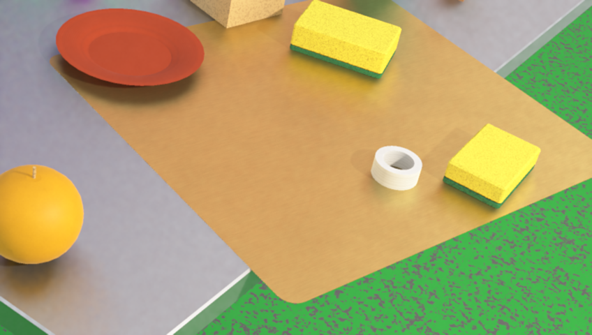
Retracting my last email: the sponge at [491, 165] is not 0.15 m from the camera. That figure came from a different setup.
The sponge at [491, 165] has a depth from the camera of 1.07 m.
